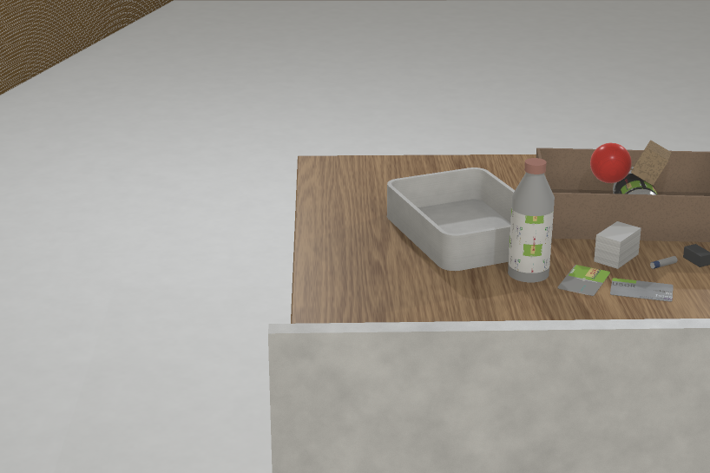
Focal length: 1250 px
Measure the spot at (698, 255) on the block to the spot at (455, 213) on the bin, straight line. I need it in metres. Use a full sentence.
The Euclidean distance from the spot at (698, 255) on the block to the spot at (455, 213) on the bin measures 0.39m.
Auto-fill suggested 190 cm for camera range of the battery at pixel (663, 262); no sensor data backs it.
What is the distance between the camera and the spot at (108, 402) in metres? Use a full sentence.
Seen from the camera, the spot at (108, 402) lies at a depth of 2.86m.
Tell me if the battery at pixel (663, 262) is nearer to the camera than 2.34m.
yes
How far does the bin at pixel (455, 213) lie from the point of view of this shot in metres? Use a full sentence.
The camera is separated from the bin at pixel (455, 213) by 2.01m.
